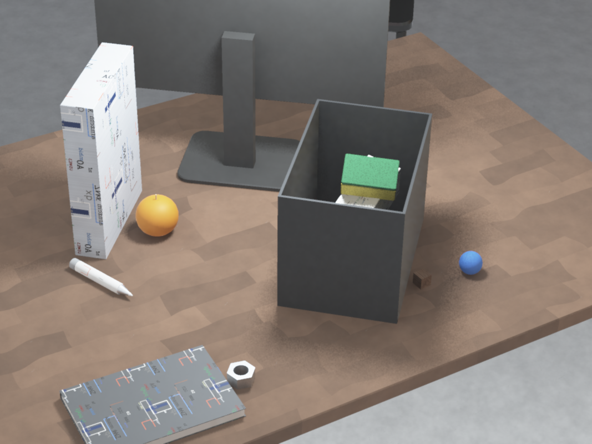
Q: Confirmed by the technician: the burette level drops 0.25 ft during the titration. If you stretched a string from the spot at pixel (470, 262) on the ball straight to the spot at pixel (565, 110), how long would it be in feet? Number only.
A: 6.9
